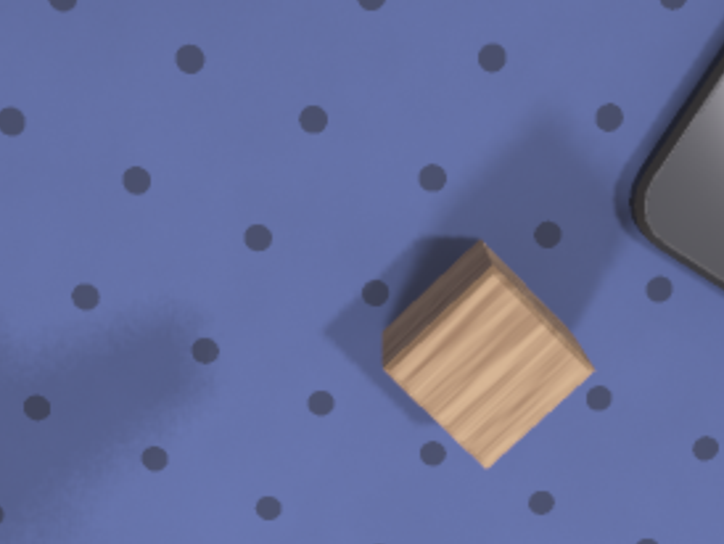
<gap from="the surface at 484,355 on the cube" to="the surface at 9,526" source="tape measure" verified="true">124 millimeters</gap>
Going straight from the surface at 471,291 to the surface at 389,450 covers 57 millimeters.
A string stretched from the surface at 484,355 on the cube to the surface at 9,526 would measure 124 millimeters.
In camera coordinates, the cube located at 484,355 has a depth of 251 millimeters.
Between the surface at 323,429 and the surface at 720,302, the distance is 97 millimeters.
